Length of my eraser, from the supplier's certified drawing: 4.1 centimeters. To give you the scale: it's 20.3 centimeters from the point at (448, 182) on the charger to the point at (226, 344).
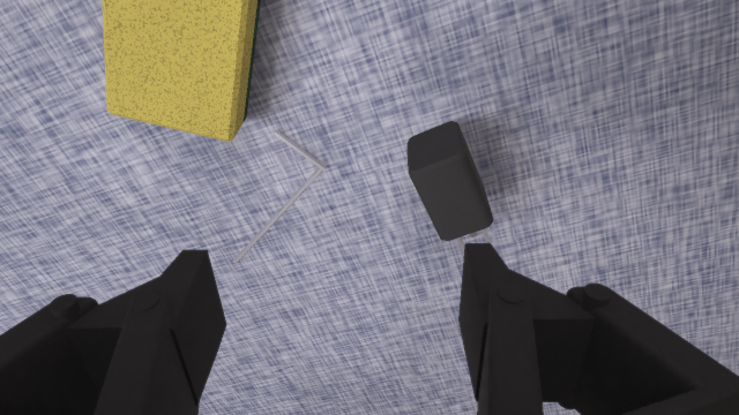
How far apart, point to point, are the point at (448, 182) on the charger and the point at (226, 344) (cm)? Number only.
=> 20.3
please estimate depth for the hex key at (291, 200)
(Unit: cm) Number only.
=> 27
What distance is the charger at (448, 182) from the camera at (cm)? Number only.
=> 22
